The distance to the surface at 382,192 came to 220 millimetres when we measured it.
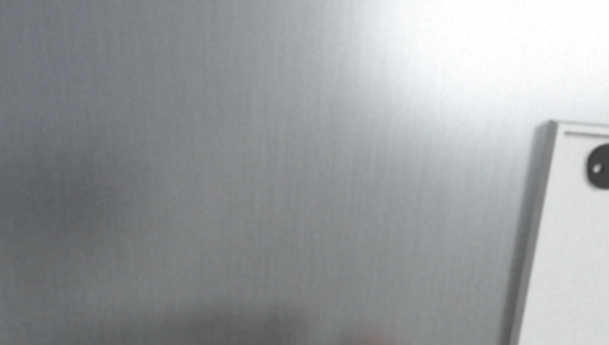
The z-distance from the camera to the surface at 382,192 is 220 millimetres.
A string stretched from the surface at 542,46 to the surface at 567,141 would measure 41 millimetres.
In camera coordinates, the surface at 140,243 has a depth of 245 millimetres.
